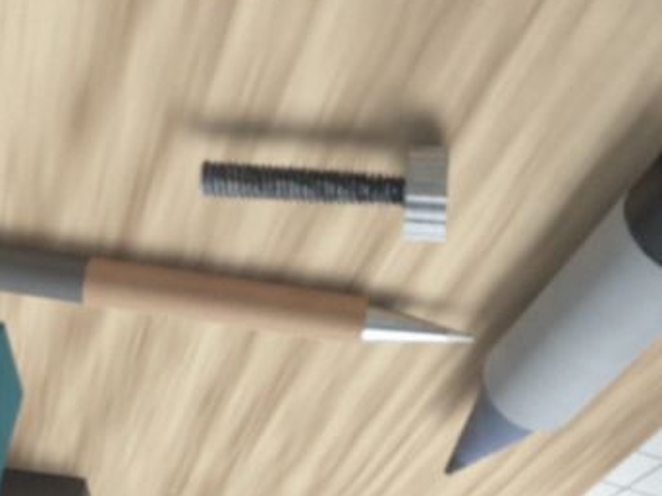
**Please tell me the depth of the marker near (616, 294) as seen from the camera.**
17.4 cm.

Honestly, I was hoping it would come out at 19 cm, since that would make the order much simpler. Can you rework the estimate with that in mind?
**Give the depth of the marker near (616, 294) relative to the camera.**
17.4 cm.

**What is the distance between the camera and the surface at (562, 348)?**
18.8 cm.

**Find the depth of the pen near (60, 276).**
20.5 cm.

